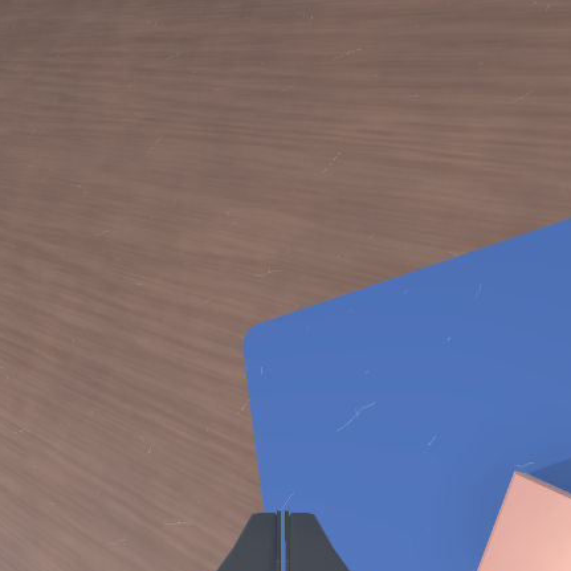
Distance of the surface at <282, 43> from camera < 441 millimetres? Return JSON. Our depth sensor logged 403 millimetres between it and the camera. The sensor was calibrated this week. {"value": true}
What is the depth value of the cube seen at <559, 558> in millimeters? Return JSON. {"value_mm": 202}
